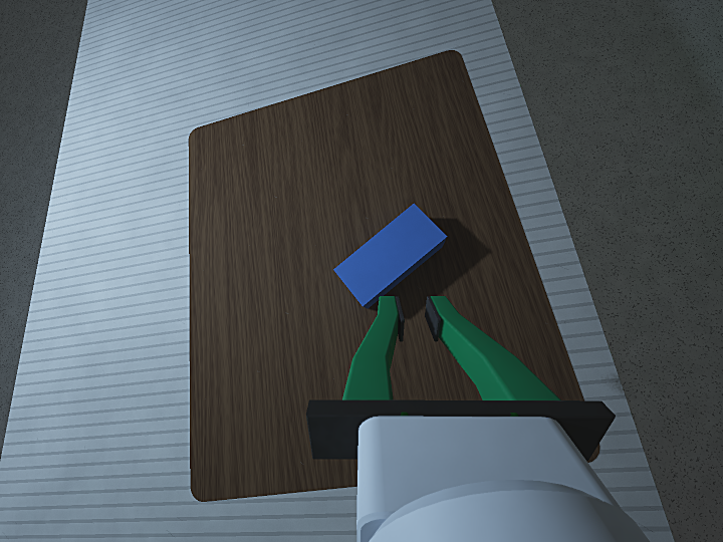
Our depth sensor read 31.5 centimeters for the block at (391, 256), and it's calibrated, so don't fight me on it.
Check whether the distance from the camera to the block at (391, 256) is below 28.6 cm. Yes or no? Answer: No
